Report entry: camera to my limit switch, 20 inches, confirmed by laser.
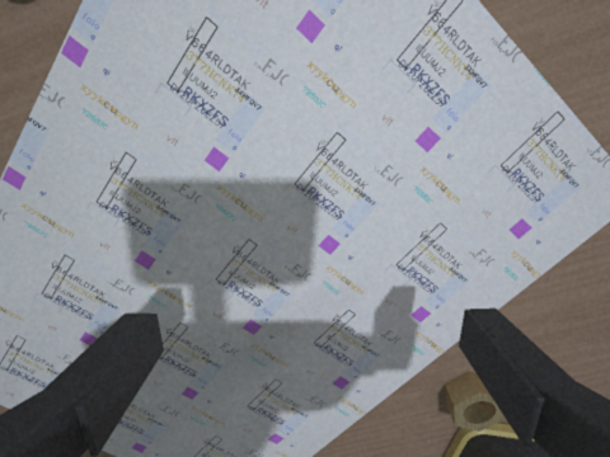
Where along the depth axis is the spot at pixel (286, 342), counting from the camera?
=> 6.5 inches
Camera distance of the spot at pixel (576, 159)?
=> 4.9 inches
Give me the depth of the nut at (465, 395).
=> 6.3 inches
